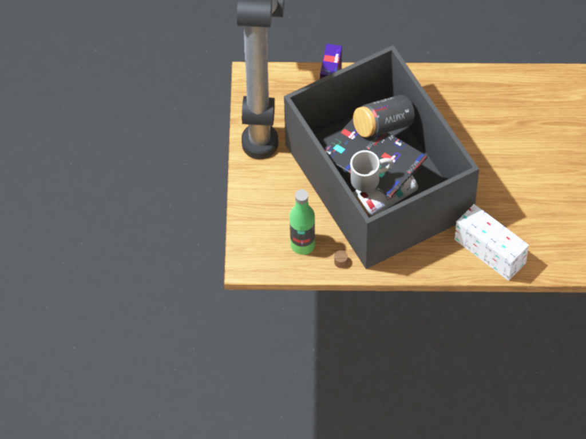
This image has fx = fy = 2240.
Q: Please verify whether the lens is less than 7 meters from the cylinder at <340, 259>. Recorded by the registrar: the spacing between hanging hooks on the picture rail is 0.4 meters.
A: Yep.
